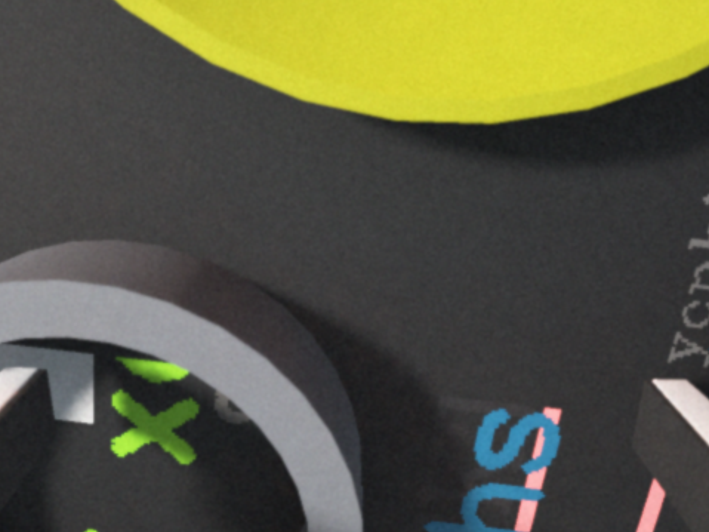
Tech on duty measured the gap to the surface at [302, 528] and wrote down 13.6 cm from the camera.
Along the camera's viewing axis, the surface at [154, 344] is 9.8 cm out.
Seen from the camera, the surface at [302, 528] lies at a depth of 13.6 cm.
